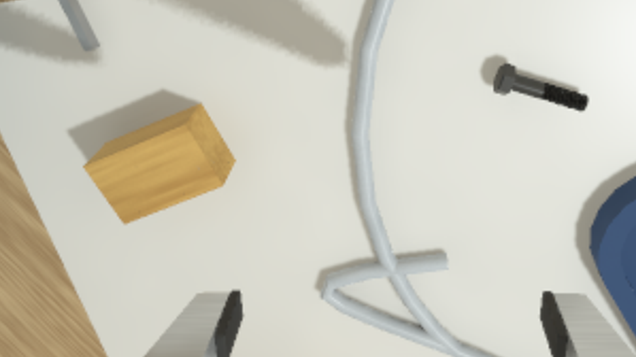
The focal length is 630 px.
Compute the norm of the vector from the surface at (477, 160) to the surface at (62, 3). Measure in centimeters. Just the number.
14.5
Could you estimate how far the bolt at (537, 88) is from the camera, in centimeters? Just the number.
19.6
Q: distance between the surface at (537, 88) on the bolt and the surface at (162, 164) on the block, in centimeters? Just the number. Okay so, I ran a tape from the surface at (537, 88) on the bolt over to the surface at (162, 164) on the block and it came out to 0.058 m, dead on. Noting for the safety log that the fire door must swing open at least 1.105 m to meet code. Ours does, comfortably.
5.8
